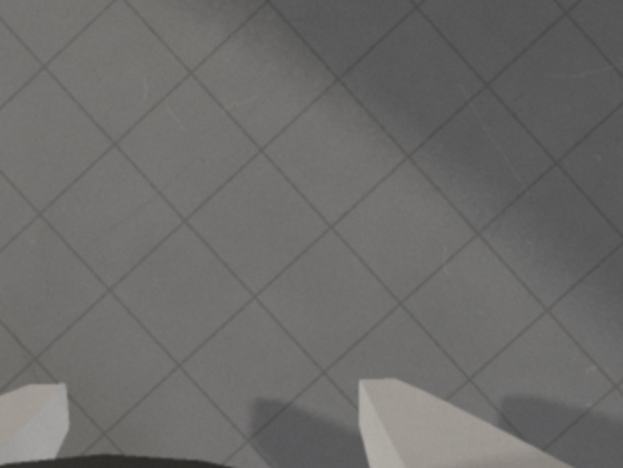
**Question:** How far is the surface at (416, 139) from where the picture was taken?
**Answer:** around 20.3 centimetres

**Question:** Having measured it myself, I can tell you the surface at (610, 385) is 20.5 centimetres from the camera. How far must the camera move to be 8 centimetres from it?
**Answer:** 12.5 centimetres

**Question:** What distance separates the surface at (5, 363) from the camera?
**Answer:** around 19.6 centimetres

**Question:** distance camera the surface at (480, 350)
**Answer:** around 20.3 centimetres

